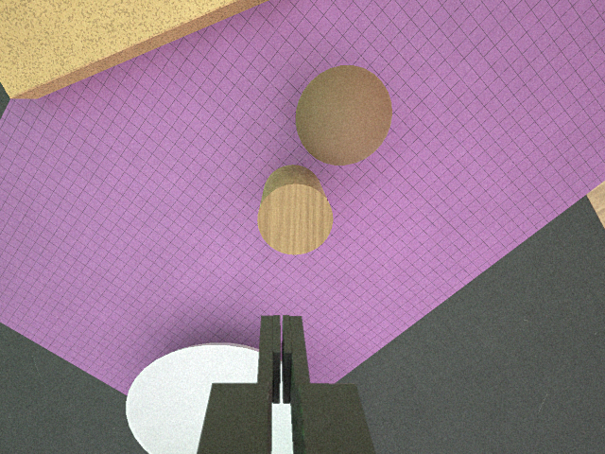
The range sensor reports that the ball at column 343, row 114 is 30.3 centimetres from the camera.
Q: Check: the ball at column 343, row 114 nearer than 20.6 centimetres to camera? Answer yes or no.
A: No
